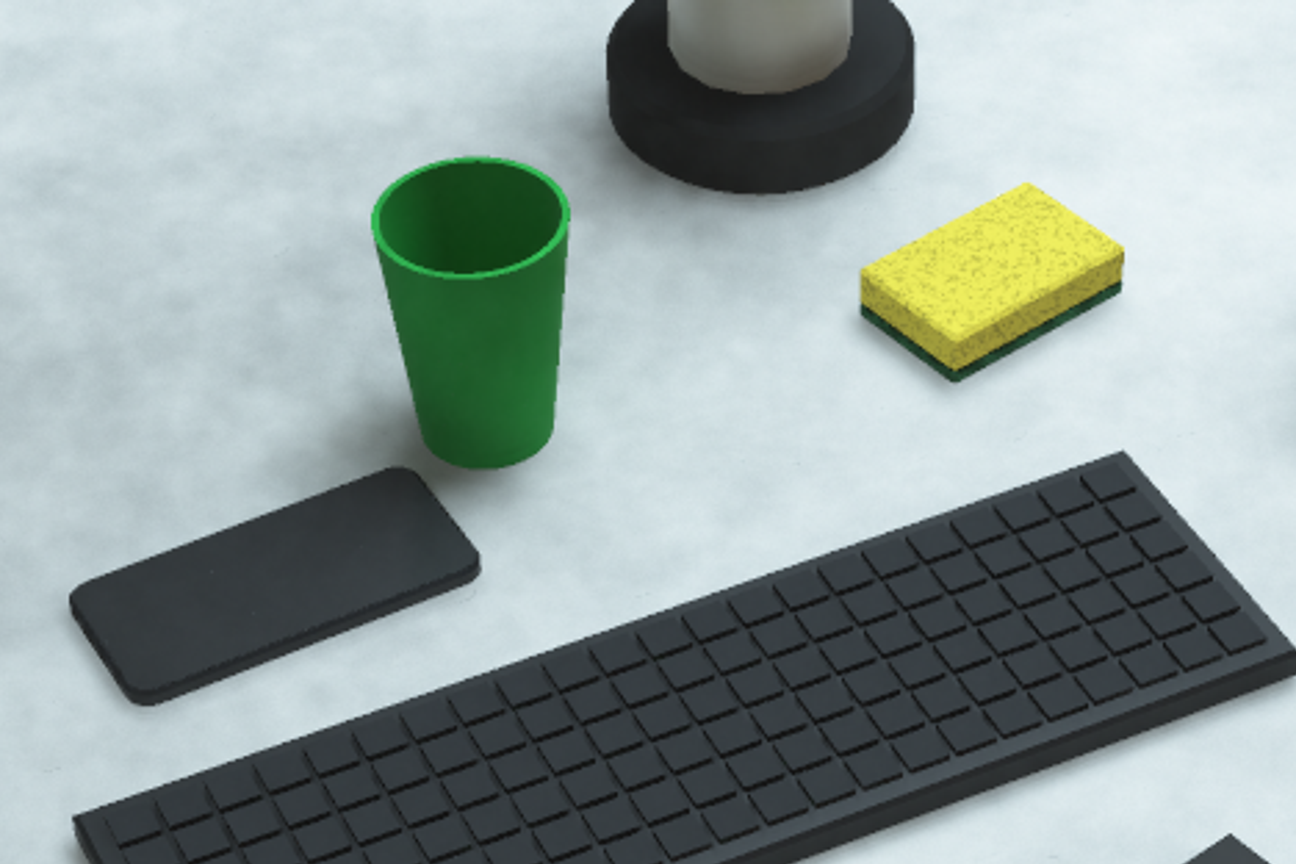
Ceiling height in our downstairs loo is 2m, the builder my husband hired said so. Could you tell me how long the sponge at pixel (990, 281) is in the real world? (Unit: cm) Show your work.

Depth ≈ 161.8 cm
Edge pixels: (889, 336), (1093, 224)
Size in the image = √((1093 − 889)² + (336 − 224)²) = 233 px
Focal length ≈ 3960 px
Physical size = depth × size in the image ÷ focal length = 161.8 × 233 ÷ 3960 = 9.5 cm
